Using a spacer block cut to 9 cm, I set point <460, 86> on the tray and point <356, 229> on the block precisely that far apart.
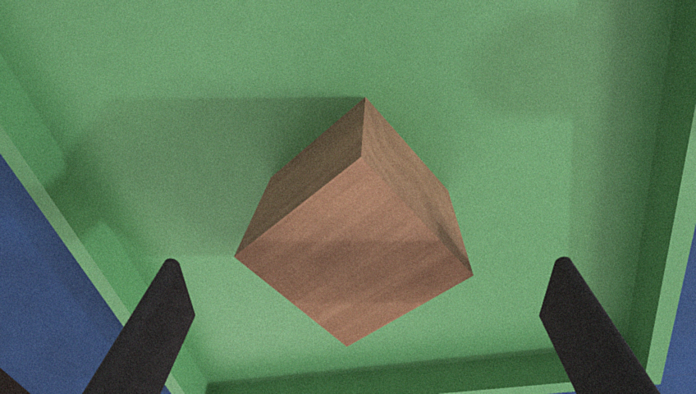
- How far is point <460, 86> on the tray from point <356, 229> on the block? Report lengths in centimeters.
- 9 cm.
